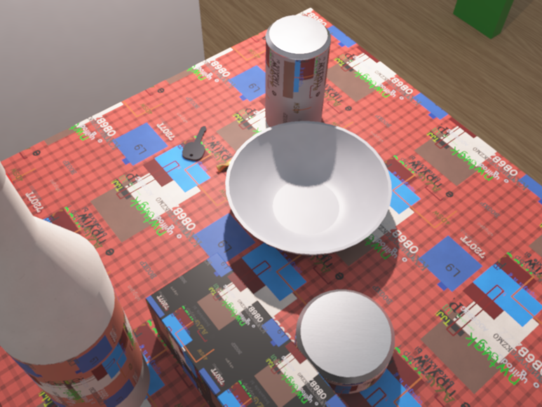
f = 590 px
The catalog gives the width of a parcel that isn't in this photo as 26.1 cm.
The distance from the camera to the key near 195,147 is 65.7 cm.
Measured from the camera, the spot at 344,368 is 48.2 cm away.
